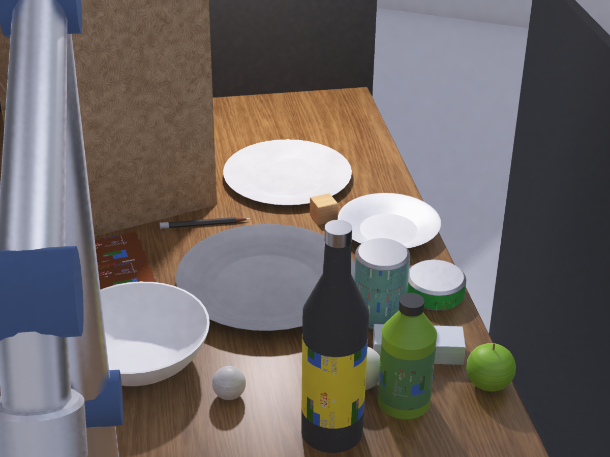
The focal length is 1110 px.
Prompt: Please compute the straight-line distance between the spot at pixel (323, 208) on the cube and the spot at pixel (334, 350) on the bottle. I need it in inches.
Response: 20.3 in

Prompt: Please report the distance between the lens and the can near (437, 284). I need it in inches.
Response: 61.6 in

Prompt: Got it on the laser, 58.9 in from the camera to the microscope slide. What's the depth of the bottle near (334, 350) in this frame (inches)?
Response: 49.2 in

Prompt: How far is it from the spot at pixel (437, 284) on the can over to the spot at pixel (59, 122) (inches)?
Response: 34.2 in

